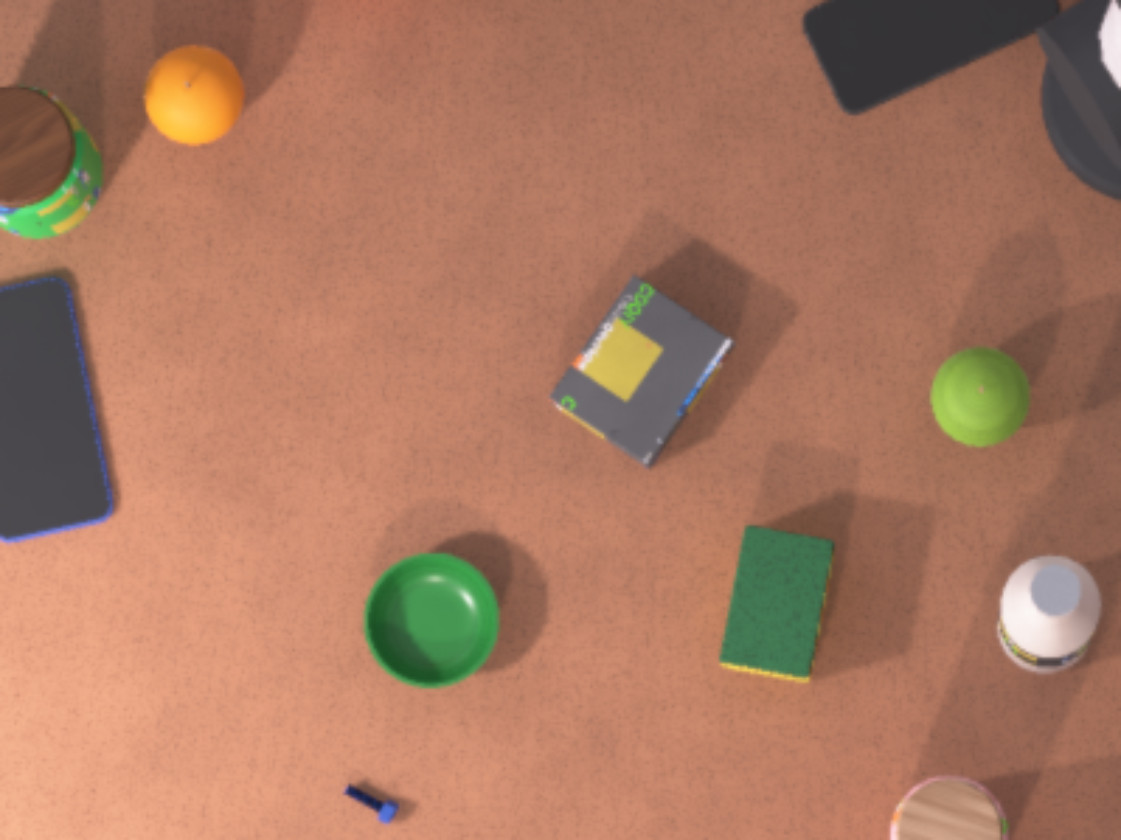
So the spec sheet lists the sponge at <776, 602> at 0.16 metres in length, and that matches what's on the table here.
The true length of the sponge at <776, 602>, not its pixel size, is 0.16 metres.
